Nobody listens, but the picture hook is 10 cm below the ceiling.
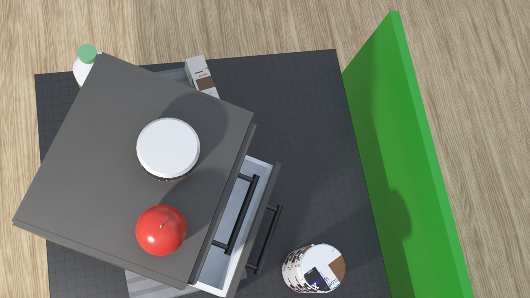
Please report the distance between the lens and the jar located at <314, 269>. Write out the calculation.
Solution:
Real span ≈ 8.2 cm
Opposite edges: (314, 243), (314, 292)
Span in the image = 292 − 243 = 49 px
Focal length ≈ 510 px
Distance = focal length × real span ÷ span in the image = 510 × 8.2 ÷ 49 = 85.3 cm
